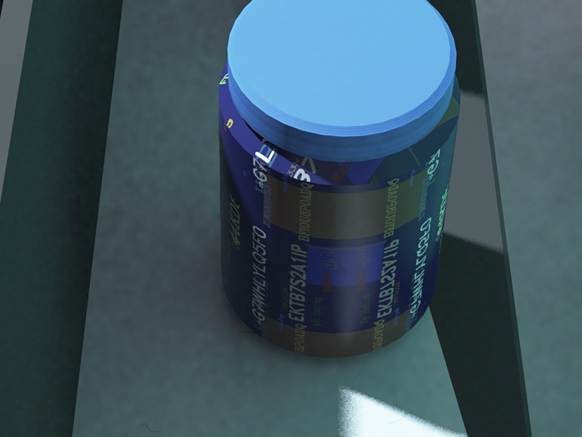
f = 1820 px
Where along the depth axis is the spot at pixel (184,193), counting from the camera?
63.9 centimeters, roughly.
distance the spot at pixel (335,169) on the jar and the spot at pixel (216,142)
Straight line: 14 centimeters.
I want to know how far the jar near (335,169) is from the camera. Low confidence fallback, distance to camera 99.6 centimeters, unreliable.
Around 52.1 centimeters.
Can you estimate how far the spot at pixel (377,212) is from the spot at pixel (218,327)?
It comes to 9.3 centimeters.
